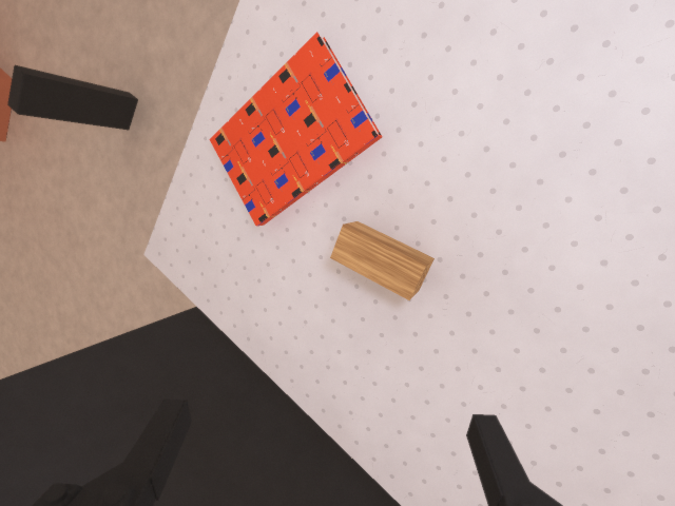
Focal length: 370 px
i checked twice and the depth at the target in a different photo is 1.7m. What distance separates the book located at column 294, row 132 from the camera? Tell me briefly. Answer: Approximately 0.475m.
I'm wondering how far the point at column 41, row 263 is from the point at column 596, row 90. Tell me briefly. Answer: Somewhere around 2.842m.
